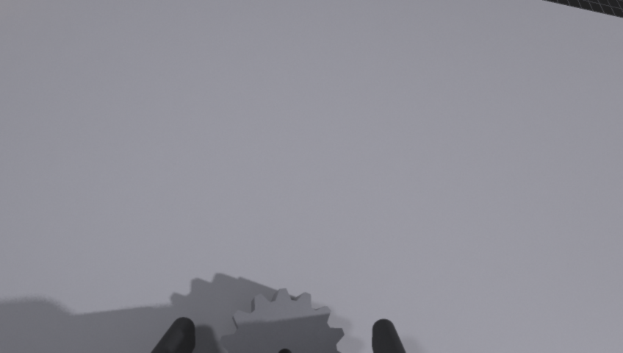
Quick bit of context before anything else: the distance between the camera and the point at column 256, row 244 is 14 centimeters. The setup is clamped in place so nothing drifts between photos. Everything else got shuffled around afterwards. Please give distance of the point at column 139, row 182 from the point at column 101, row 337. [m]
Straight line: 0.056 metres.
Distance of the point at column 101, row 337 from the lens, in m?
It's 0.116 metres away.
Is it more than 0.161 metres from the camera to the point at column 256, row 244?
nope
